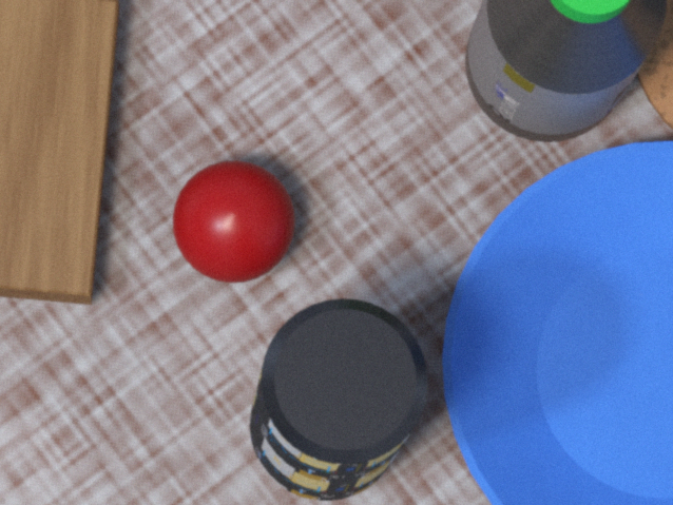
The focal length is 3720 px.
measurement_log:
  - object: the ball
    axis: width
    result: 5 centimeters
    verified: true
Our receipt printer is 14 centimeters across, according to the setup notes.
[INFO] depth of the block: 154 centimeters.
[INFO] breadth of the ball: 5 centimeters.
